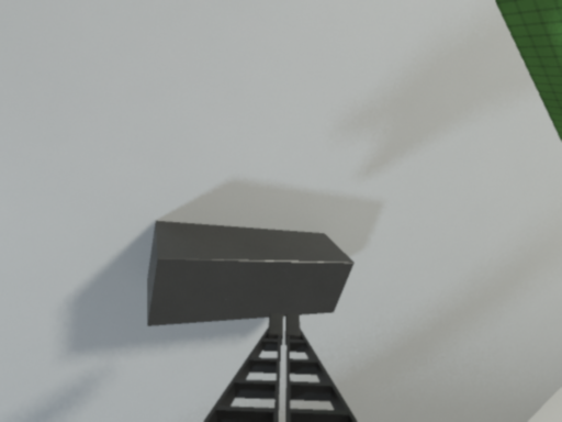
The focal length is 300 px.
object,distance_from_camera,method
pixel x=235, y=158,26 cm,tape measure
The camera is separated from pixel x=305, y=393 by 15.4 cm.
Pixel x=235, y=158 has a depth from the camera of 26 cm.
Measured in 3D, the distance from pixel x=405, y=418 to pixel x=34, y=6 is 86.1 cm.
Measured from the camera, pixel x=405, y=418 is 65.8 cm away.
